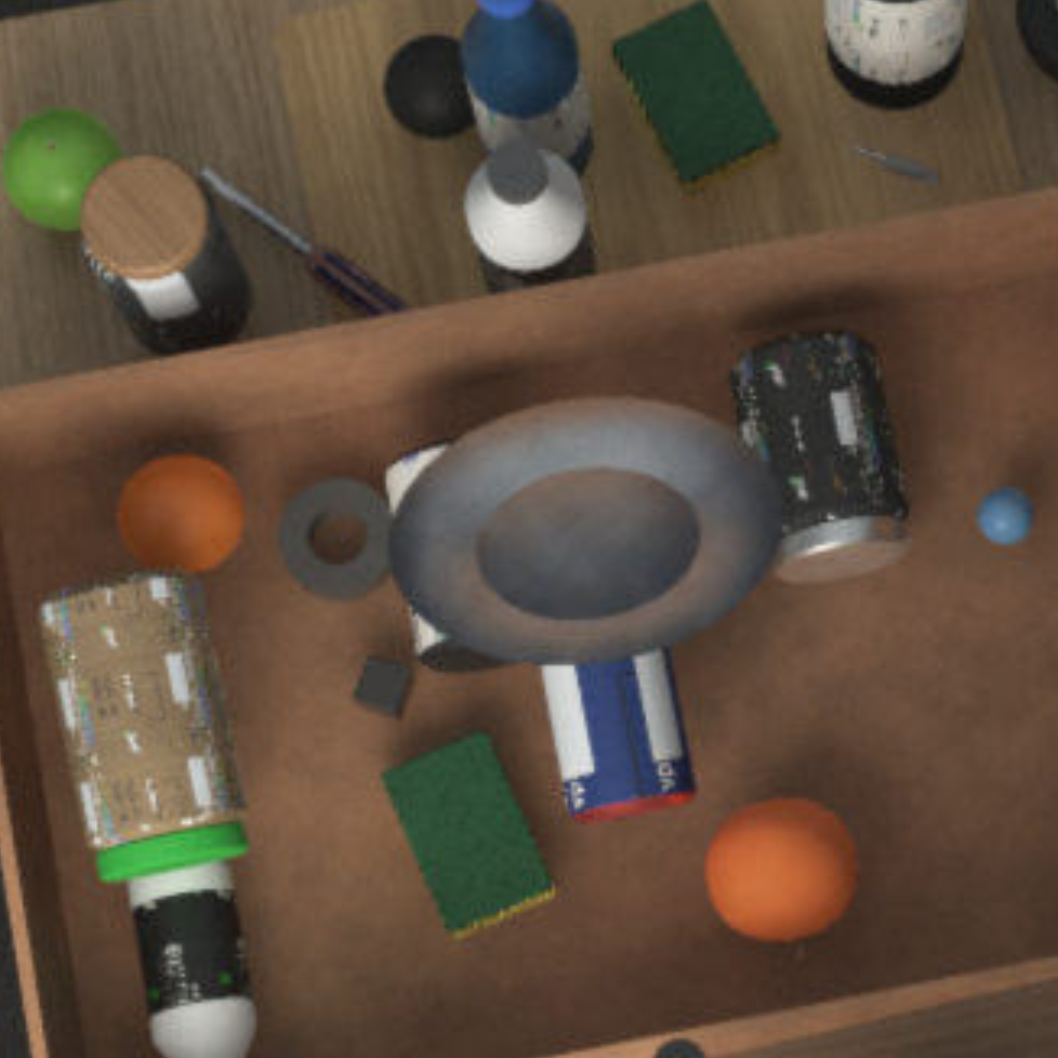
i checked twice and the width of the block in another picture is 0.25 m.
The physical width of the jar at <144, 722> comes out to 0.08 m.
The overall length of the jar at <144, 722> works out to 0.15 m.
